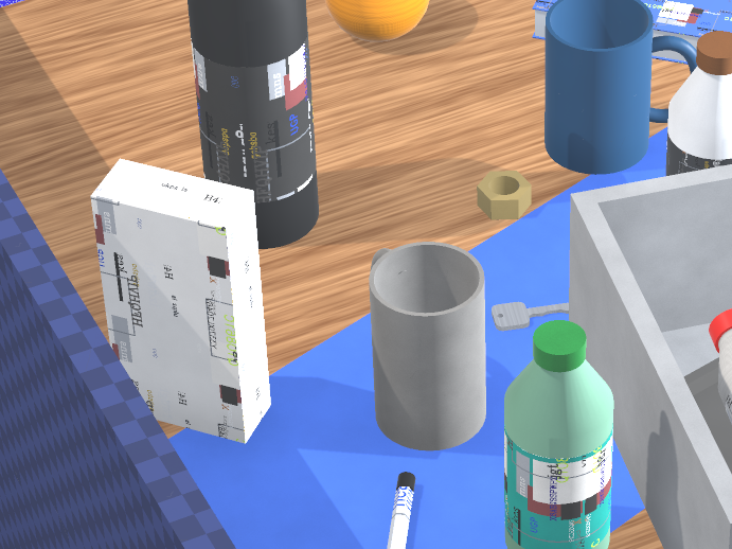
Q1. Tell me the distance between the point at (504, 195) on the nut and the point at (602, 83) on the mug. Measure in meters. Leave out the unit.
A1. 0.1

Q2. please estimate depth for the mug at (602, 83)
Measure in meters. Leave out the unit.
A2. 1.91

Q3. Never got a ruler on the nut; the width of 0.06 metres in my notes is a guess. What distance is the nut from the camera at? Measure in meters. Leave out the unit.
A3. 1.92

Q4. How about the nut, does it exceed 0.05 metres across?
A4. no

